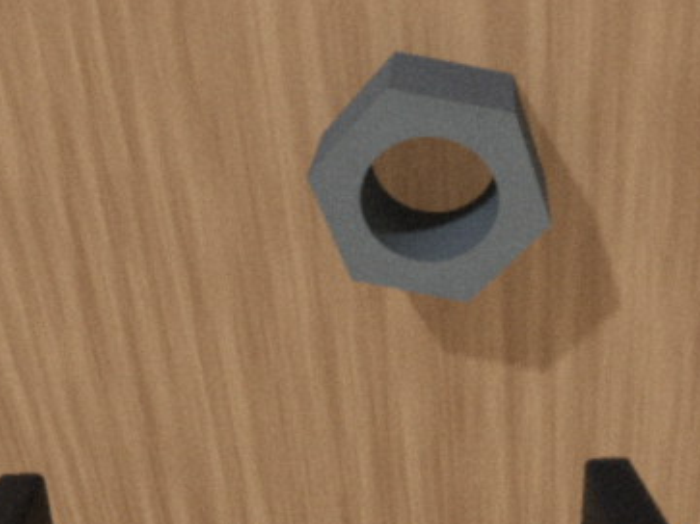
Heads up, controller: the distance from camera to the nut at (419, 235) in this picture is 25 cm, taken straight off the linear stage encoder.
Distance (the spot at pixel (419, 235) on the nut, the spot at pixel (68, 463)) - 14 cm
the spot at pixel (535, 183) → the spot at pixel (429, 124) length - 3 cm
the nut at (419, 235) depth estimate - 25 cm
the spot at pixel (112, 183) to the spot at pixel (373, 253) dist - 7 cm
